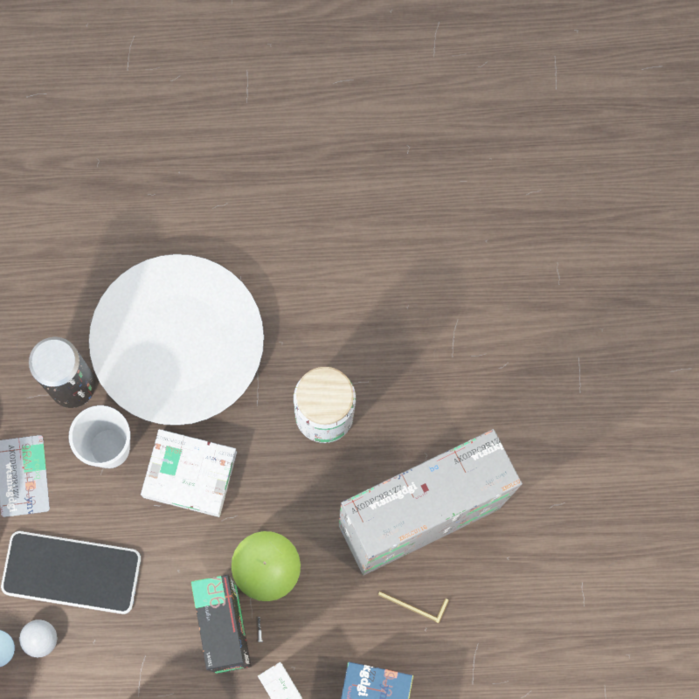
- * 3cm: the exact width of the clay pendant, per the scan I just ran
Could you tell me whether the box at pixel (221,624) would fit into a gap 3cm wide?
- no
